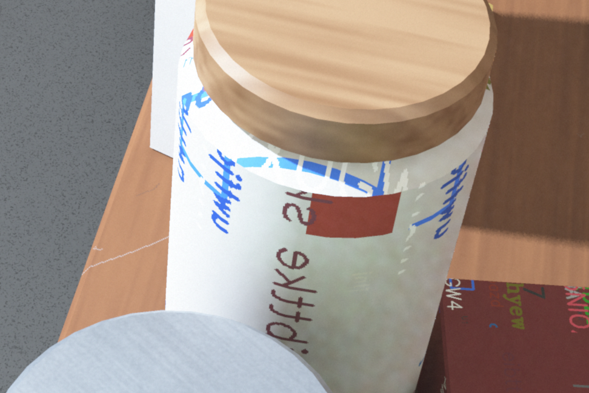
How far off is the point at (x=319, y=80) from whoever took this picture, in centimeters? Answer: 28 cm
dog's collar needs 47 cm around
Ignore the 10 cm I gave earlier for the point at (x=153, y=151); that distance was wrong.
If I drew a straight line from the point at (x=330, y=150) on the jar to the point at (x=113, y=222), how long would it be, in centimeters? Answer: 17 cm
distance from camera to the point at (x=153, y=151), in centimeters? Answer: 46 cm
